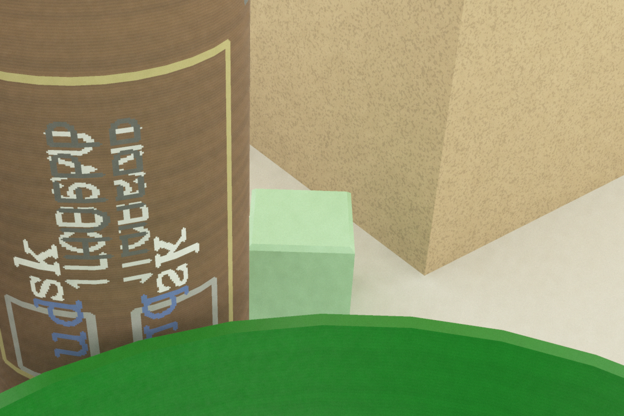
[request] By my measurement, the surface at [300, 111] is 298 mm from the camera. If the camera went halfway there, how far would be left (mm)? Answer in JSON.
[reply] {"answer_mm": 149}
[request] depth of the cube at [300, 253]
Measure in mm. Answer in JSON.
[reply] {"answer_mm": 237}
